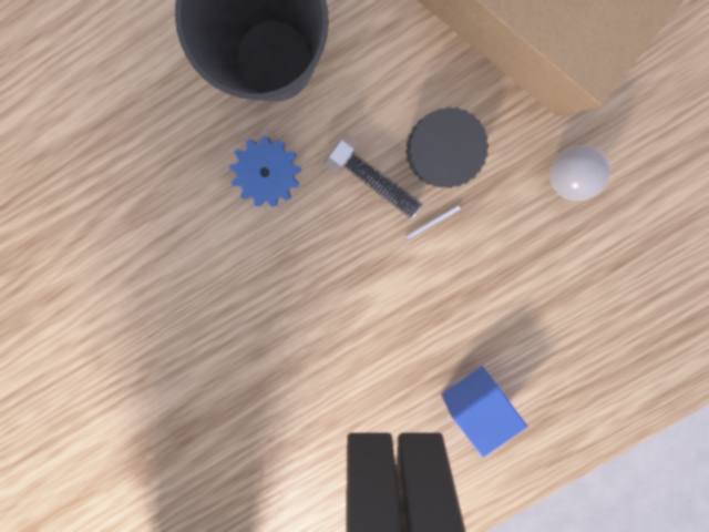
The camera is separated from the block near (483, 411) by 37 cm.
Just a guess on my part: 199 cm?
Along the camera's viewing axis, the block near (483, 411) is 37 cm out.
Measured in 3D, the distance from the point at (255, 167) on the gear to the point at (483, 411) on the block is 24 cm.
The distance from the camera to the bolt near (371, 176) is 36 cm.
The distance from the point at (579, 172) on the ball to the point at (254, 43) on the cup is 24 cm.
